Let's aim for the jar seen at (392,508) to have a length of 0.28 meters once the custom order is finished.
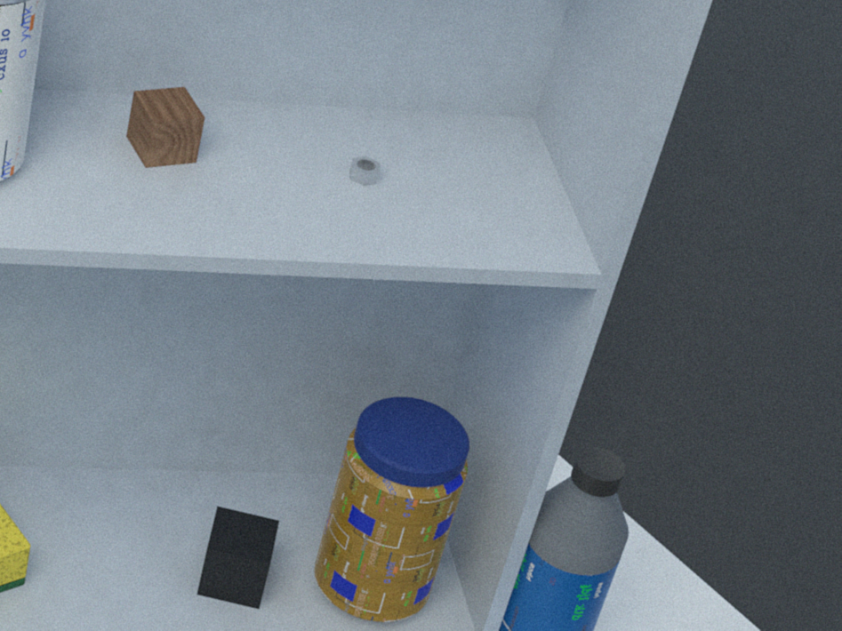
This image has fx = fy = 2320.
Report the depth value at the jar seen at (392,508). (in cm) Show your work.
Physical span: about 14.4 cm
Edges: (357, 617), (424, 400)
Span in the image = sqrt((424 - 357)^2 + (617 - 400)^2) = 227 px
Depth = focal length * physical span / span in the image = 2320 * 14.4 / 227 = 147.2 cm
